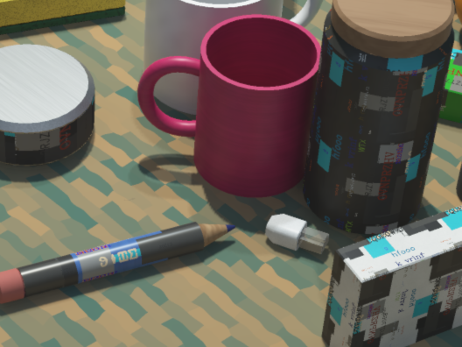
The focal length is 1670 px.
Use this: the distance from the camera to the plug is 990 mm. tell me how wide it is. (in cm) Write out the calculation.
Depth ≈ 99.0 cm (given)
Edges: (292, 249), (301, 220)
Span in pixels = sqrt((301 - 292)^2 + (249 - 220)^2) = 30 px
True span = depth * span in pixels / focal length = 99.0 * 30 / 1670 = 1.8 cm
